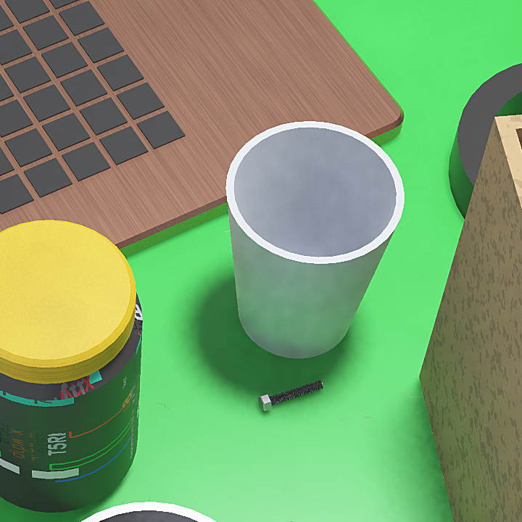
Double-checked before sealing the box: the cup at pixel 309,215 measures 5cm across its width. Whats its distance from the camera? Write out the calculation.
Real size = 5.0 cm (your figure)
Opposite edges: (227, 201), (375, 271)
Size in pixels = sqrt((375 - 227)^2 + (271 - 201)^2) = 164 px
Focal length ≈ 1790 px
Distance from the camera = focal length * real size / size in pixels = 1790 * 5.0 / 164 = 54.6 cm
